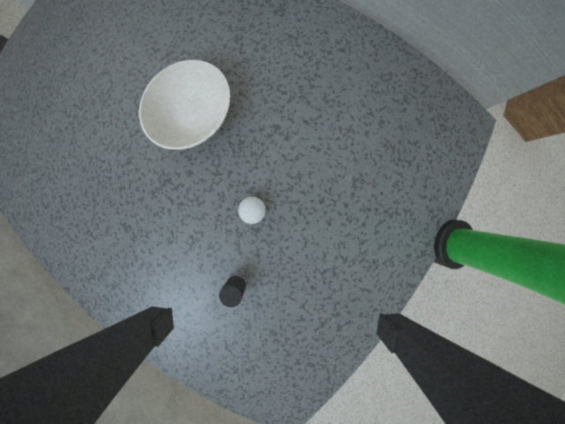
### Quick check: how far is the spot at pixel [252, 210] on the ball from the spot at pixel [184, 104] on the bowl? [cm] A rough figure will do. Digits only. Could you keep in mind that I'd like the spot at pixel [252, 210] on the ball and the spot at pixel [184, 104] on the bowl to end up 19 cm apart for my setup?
22

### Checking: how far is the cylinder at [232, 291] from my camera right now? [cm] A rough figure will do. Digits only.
36

